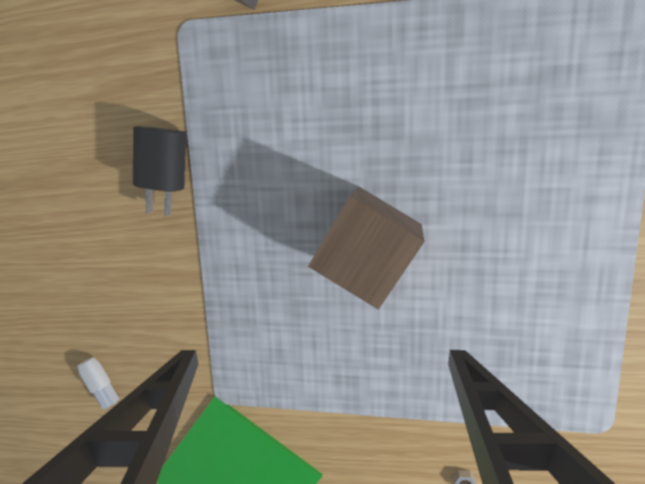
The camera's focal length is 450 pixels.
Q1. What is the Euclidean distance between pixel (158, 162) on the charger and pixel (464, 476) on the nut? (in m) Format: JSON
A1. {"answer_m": 0.281}

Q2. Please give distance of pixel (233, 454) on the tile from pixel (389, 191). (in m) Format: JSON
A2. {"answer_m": 0.225}

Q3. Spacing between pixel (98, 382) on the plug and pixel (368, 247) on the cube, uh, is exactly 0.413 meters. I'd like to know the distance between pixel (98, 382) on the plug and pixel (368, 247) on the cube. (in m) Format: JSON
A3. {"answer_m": 0.413}

